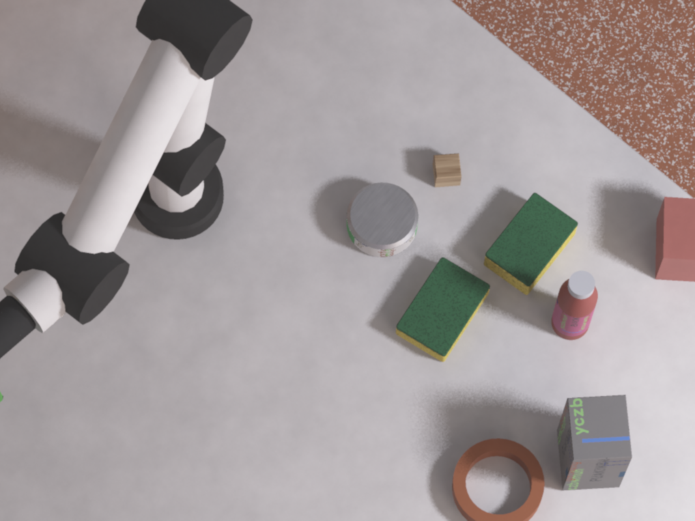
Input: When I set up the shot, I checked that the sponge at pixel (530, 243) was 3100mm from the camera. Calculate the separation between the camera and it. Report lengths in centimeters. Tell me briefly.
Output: From what you told me, 310 cm.
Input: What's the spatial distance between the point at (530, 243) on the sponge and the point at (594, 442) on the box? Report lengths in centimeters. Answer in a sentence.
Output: It comes to 28 cm.
